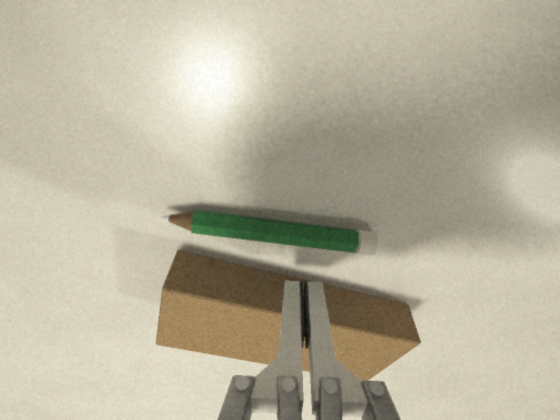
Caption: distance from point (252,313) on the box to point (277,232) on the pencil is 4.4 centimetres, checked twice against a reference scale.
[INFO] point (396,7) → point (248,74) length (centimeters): 4.5
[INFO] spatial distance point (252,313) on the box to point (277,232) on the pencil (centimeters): 4.4
